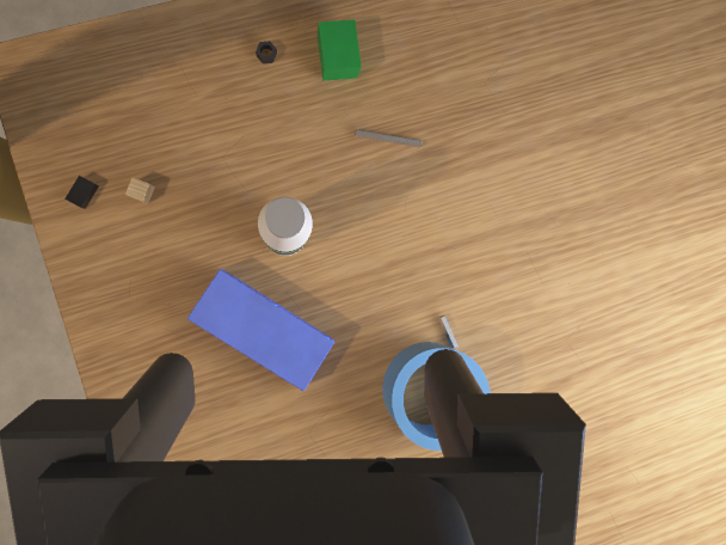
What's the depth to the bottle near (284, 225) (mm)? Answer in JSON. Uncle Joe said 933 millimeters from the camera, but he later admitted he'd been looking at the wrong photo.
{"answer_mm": 381}
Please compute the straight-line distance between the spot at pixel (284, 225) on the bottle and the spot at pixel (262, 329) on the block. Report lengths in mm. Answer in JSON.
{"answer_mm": 146}
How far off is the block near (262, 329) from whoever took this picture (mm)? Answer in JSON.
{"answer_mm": 489}
